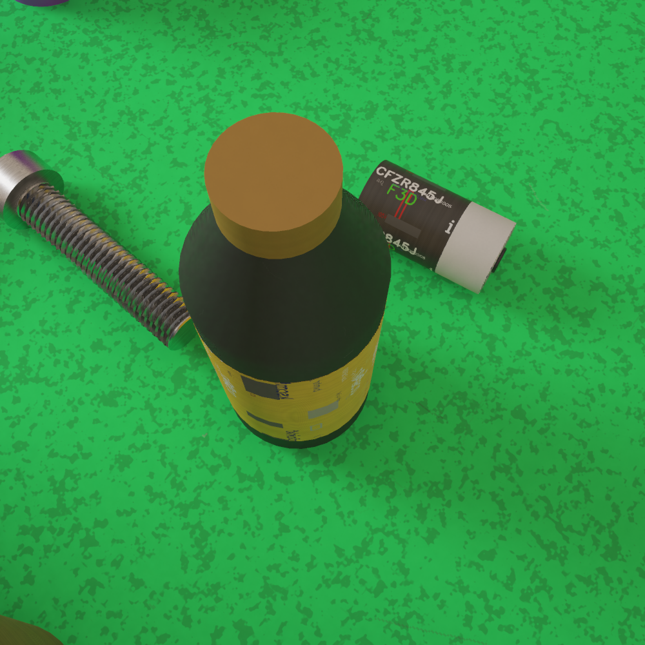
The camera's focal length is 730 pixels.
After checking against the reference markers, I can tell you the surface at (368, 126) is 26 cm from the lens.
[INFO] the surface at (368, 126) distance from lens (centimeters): 26
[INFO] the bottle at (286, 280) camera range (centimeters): 13
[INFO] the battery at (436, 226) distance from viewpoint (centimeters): 21.9
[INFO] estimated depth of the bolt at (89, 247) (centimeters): 22.2
